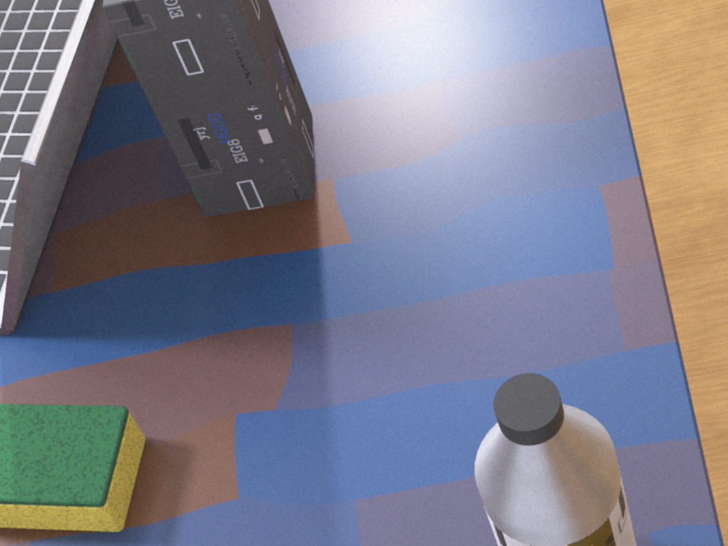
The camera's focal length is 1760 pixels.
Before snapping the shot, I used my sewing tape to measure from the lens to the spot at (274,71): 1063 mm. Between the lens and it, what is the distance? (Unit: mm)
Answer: 1063 mm
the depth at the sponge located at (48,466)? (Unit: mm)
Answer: ~1007 mm
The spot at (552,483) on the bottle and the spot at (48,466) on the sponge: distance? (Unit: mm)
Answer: ~338 mm
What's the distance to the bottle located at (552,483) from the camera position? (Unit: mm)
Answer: ~798 mm
